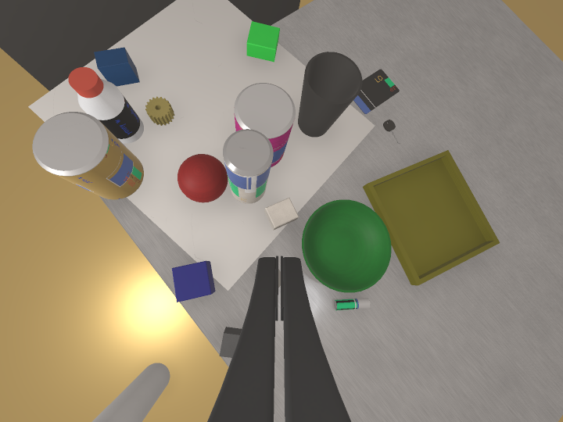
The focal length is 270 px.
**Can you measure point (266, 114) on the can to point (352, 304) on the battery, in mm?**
approx 281 mm

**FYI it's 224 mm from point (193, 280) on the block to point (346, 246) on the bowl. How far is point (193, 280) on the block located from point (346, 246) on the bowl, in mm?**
I get 224 mm.

